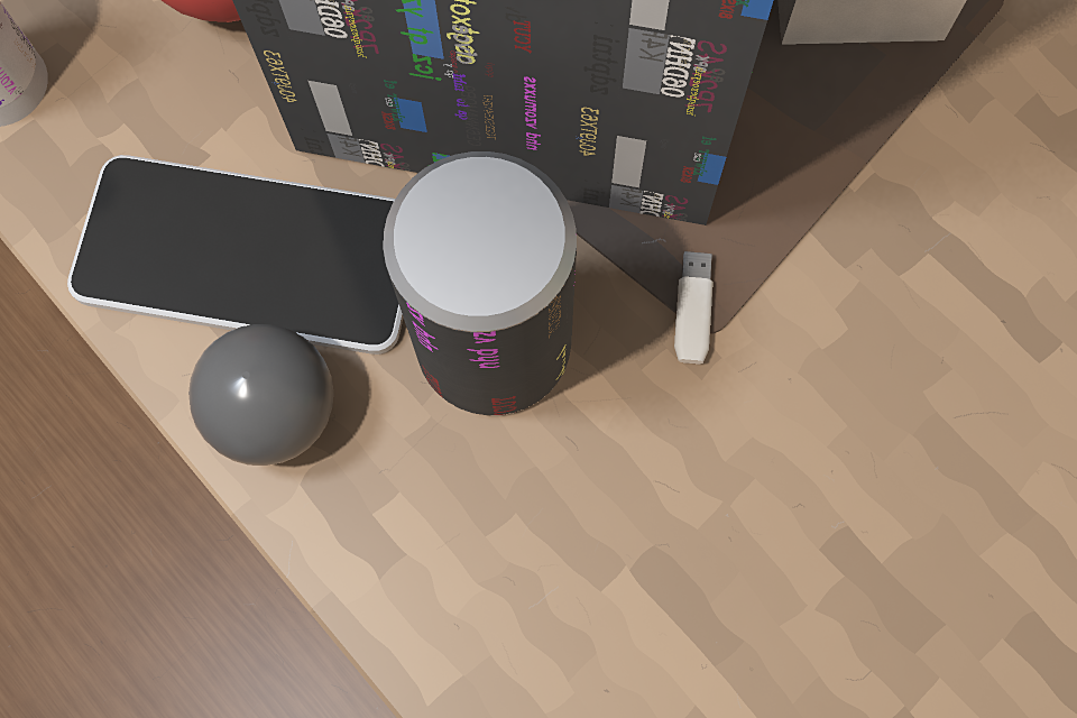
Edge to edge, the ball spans 5.5 centimeters.
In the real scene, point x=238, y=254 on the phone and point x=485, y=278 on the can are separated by 16.9 centimeters, point to point.
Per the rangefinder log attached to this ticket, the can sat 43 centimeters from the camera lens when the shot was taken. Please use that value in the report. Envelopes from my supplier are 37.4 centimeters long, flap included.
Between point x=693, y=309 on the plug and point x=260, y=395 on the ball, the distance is 18.3 centimeters.
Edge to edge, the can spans 6.1 centimeters.
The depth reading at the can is 43 centimeters.
